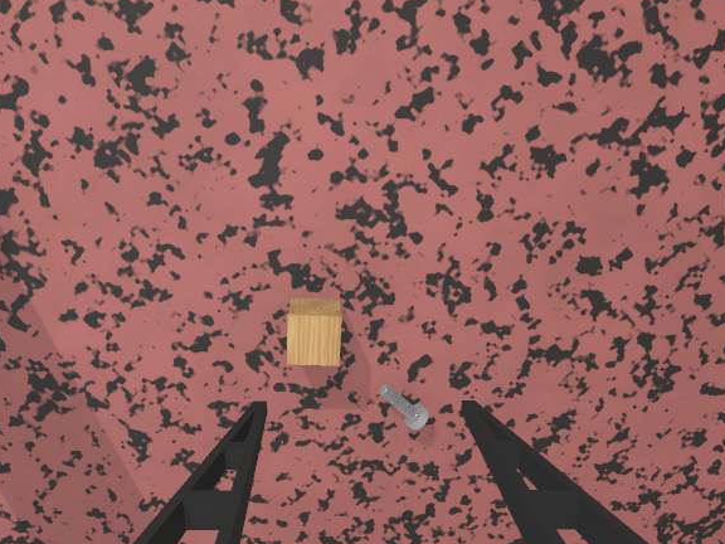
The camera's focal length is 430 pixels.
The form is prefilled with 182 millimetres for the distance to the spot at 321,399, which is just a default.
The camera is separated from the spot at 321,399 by 269 millimetres.
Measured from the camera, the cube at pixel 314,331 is 227 millimetres away.
